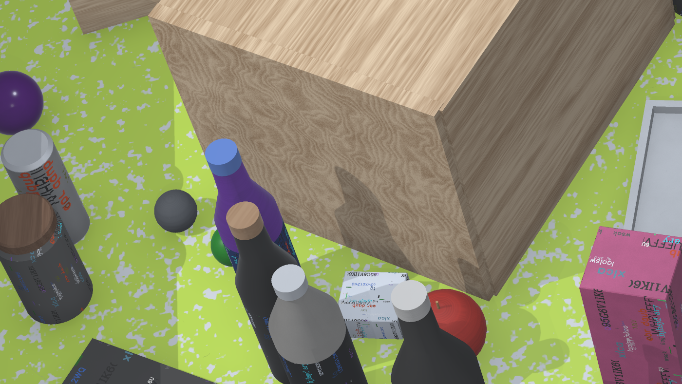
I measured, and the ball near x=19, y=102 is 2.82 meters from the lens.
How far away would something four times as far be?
Going by the figure you gave, it's 11.28 meters.
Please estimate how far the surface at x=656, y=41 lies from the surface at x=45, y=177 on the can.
0.62 meters
